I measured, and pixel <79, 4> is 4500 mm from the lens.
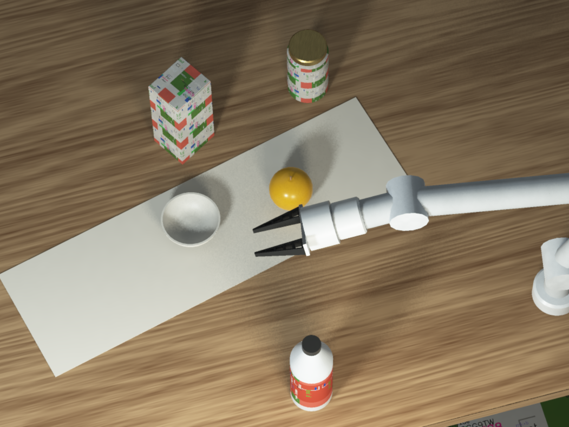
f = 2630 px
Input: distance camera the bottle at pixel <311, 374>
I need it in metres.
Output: It's 4.04 m away.
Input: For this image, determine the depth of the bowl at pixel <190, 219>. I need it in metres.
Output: The camera is 4.31 m from the bowl at pixel <190, 219>.
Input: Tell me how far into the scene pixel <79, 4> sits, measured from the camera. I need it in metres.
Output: That's 4.5 m.
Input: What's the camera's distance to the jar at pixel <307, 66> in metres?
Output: 4.3 m from the camera.
